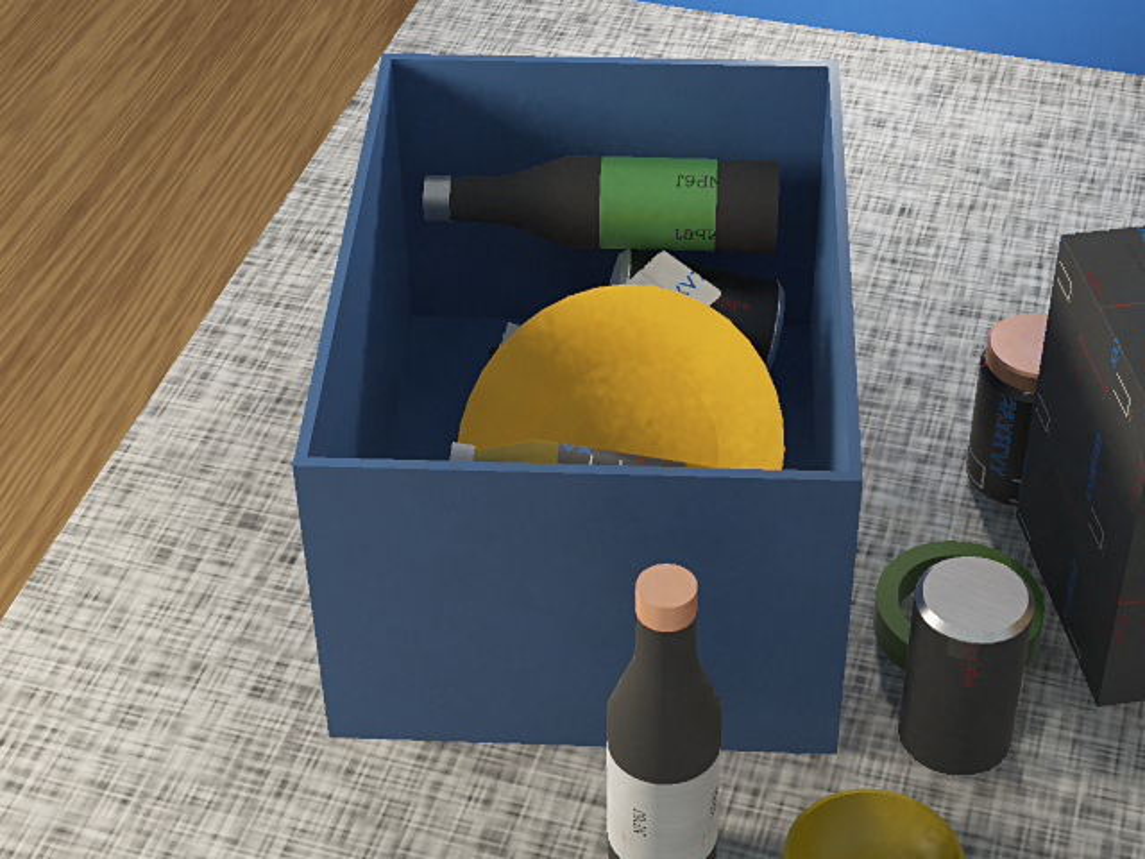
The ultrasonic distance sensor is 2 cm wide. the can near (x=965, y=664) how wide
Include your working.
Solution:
Depth ≈ 126.7 cm
Endpoints: (907, 658), (1022, 674)
Span in the image = sqrt((1022 - 907)^2 + (674 - 658)^2) = 116 px
Focal length ≈ 2260 px
Physical span = depth * span in the image / focal length = 126.7 * 116 / 2260 = 6.5 cm
